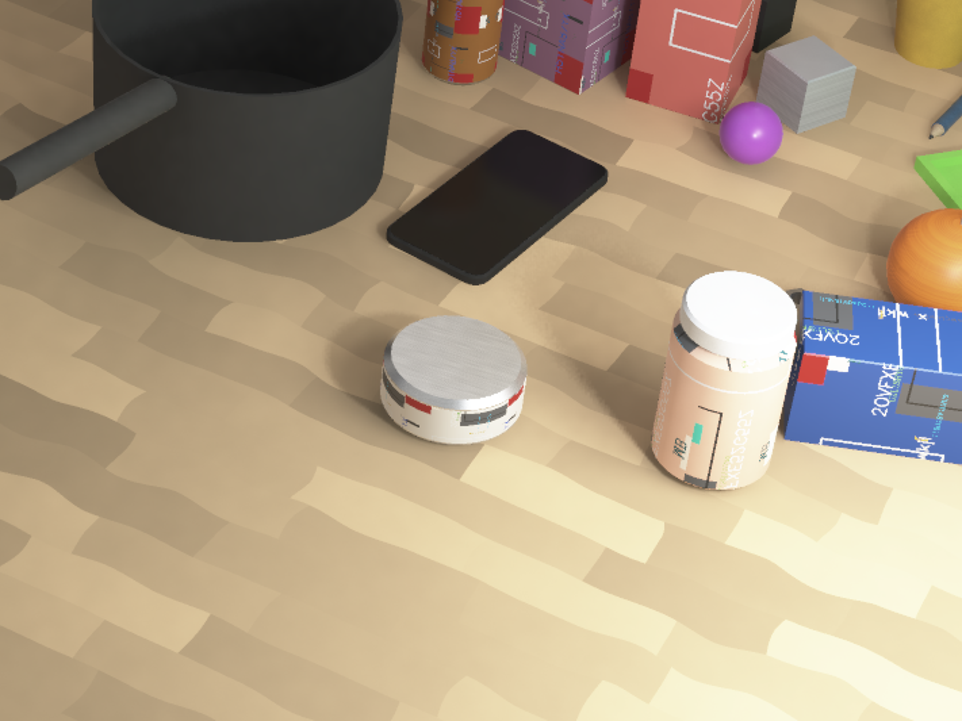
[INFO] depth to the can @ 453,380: 153 centimeters
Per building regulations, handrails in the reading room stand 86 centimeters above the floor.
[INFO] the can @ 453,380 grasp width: 8 centimeters
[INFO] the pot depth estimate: 182 centimeters
